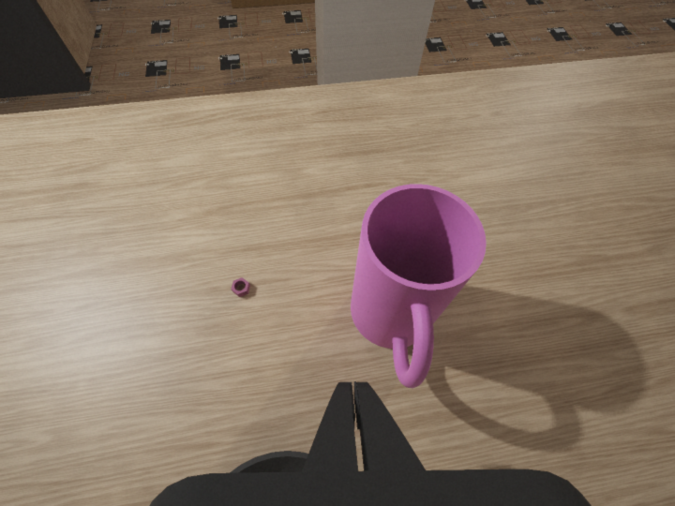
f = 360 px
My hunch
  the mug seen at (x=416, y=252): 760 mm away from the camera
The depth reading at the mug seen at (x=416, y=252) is 266 mm.
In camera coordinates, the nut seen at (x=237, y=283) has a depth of 296 mm.
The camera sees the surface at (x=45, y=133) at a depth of 376 mm.
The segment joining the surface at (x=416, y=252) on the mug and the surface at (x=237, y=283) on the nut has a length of 144 mm.
